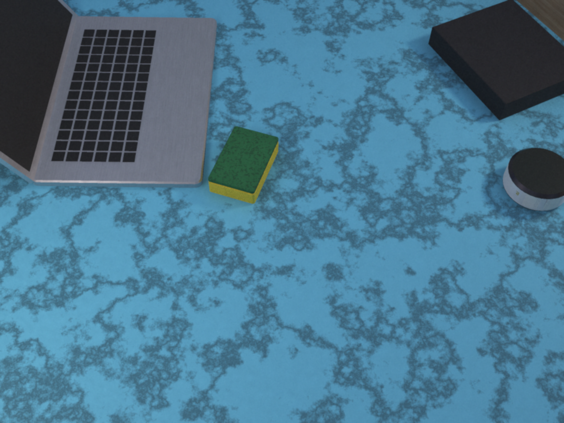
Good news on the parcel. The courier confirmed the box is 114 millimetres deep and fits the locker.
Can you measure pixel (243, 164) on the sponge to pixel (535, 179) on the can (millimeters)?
Between pixel (243, 164) on the sponge and pixel (535, 179) on the can, the distance is 376 millimetres.
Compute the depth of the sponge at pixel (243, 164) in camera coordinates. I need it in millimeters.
The sponge at pixel (243, 164) sits 916 millimetres from the camera.
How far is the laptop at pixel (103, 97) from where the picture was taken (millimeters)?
The camera is separated from the laptop at pixel (103, 97) by 1005 millimetres.
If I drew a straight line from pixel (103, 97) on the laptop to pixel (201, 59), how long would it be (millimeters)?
Measured in 3D, the distance from pixel (103, 97) on the laptop to pixel (201, 59) is 157 millimetres.
